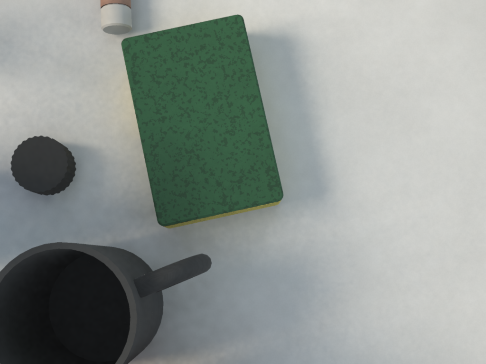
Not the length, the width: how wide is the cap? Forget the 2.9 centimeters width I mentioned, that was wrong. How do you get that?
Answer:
Depth ≈ 40.1 cm
Edges: (13, 153), (73, 177)
Apparent size = √((73 - 13)² + (177 - 153)²) = 65 px
Focal length ≈ 670 px
Actual size = depth × apparent size / focal length = 40.1 × 65 / 670 = 3.9 cm
